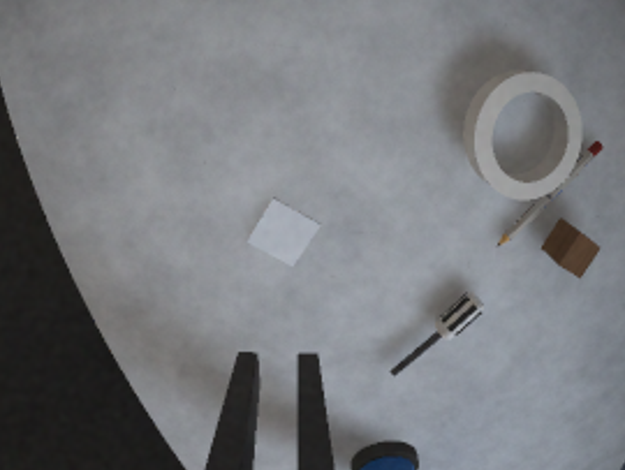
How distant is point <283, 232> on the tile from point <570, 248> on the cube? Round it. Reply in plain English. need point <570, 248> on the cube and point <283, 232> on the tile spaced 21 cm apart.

~26 cm

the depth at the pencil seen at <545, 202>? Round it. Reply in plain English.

I'd say 34 cm.

